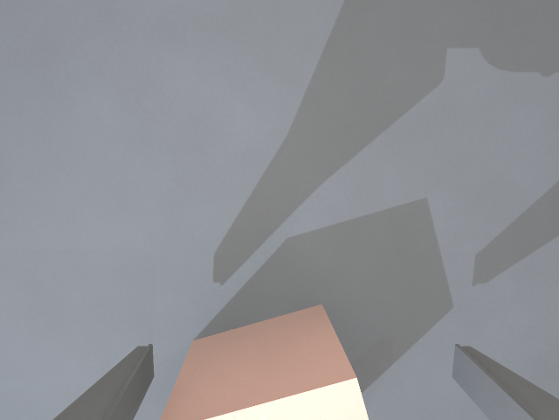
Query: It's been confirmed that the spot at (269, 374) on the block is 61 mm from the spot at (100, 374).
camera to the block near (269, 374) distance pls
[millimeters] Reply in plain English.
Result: That's 75 mm.
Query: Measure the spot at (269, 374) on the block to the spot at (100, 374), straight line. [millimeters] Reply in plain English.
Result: 61 mm
